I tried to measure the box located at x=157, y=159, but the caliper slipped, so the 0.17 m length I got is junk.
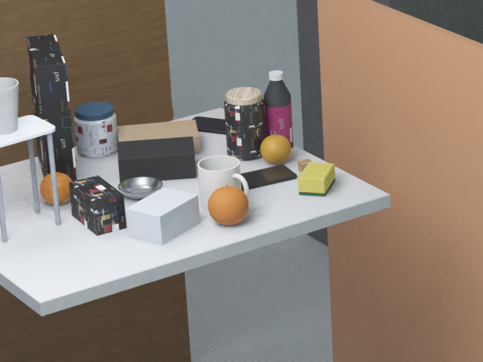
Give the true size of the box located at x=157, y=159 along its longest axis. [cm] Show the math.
Distance ~ 415.8 cm
Endpoints: (118, 162), (194, 157)
Size in the image = sqrt((194 - 118)**2 + (162 - 157)**2) = 76 px
Focal length ~ 2030 px
Physical size = distance * size in the image / focal length = 415.8 * 76 / 2030 = 15.6 cm
